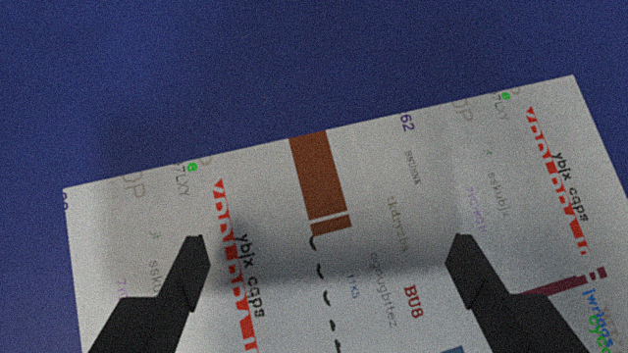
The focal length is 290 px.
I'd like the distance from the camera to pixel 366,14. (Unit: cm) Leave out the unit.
18
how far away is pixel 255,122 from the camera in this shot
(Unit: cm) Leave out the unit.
16
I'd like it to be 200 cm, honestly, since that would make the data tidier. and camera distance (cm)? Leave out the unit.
16
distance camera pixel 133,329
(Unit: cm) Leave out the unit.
9
